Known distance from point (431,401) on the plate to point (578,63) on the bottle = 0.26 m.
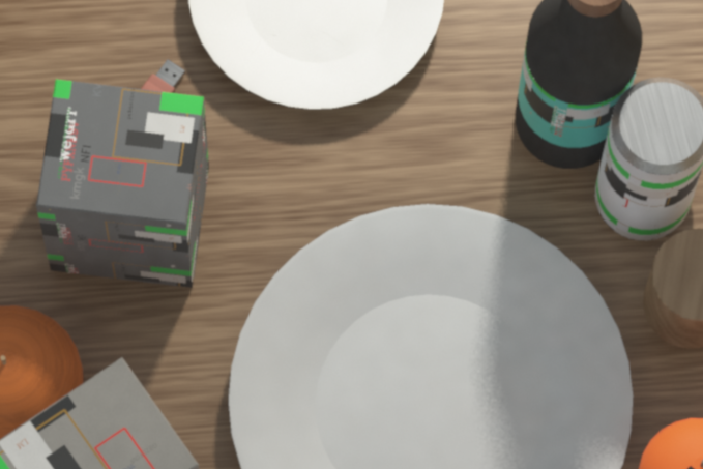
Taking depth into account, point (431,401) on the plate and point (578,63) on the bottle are 0.26 m apart.
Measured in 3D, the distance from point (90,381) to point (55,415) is 0.03 m.
